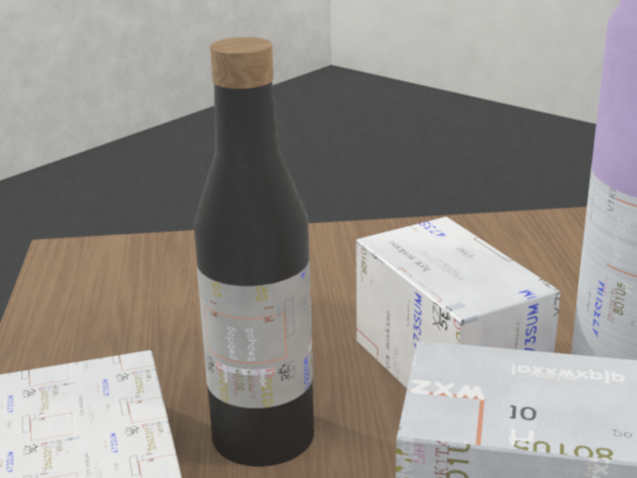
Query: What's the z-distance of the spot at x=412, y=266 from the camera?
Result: roughly 592 millimeters
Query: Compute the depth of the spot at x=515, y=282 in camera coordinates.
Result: roughly 571 millimeters
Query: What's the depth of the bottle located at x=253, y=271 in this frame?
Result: roughly 492 millimeters
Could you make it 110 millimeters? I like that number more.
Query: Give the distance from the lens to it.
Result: roughly 492 millimeters
